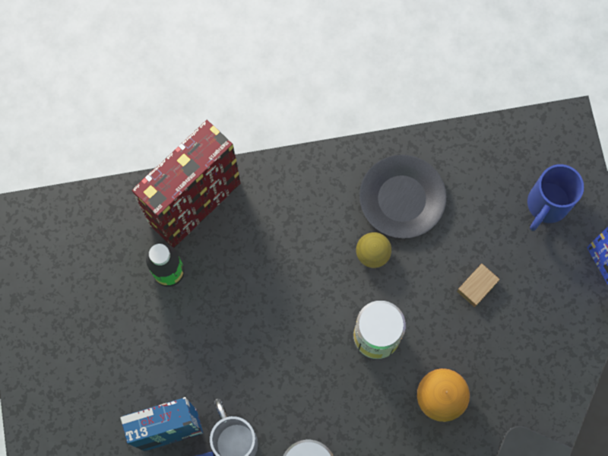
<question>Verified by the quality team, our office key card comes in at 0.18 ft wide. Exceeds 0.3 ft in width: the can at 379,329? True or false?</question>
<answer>false</answer>
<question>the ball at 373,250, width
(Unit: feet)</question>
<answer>0.2 ft</answer>
